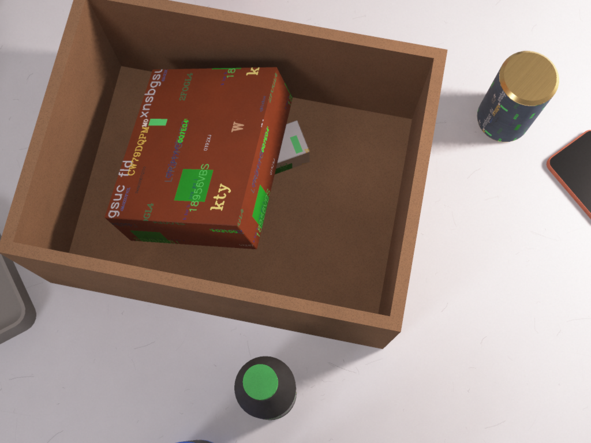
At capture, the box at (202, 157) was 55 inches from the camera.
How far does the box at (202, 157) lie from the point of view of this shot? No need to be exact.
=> 55 inches.
